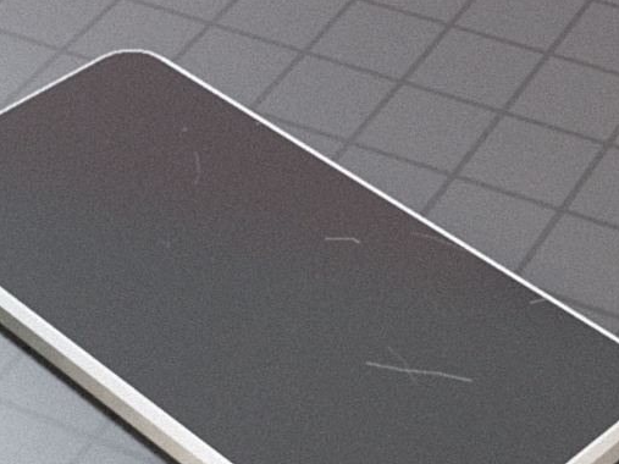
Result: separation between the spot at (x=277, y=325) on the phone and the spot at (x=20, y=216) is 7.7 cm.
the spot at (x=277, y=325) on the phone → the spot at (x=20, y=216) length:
7.7 cm
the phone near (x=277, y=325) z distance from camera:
48.6 cm
